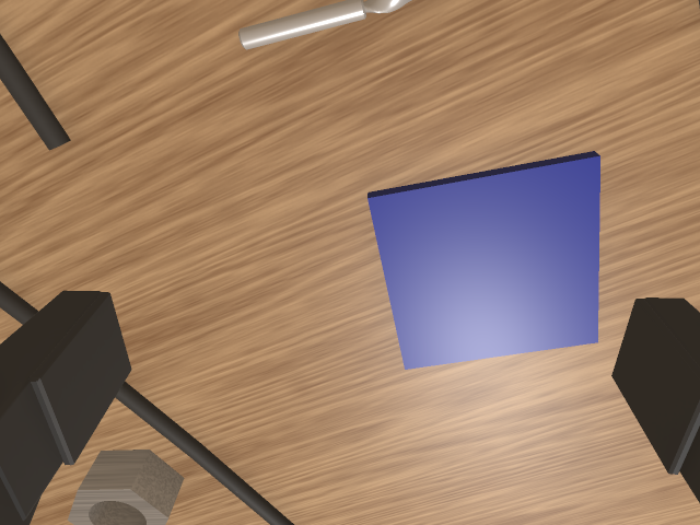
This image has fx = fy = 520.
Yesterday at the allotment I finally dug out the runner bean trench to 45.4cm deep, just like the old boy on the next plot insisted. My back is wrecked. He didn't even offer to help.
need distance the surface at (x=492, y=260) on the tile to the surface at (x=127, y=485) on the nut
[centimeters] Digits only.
17.2

